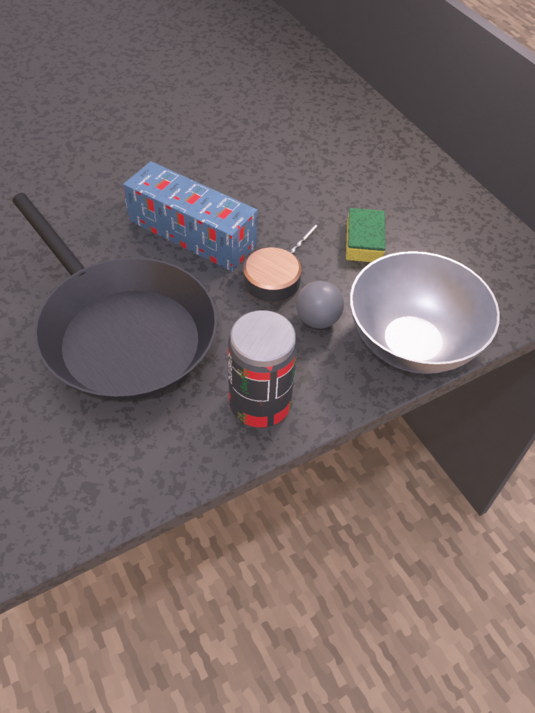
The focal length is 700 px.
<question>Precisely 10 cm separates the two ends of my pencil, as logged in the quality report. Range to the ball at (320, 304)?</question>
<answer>94.1 cm</answer>
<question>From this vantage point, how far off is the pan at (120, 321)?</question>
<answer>98.3 cm</answer>
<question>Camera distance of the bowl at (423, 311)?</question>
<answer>100.7 cm</answer>
